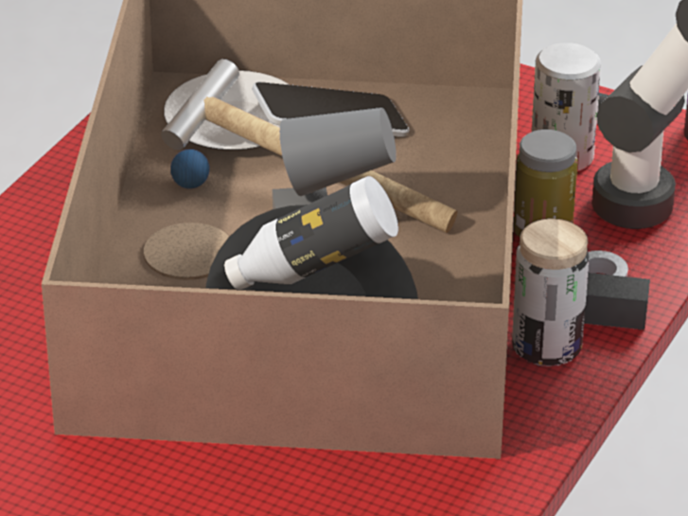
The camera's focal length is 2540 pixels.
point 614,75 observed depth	13.4 feet.
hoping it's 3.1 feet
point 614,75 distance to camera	13.4 feet.
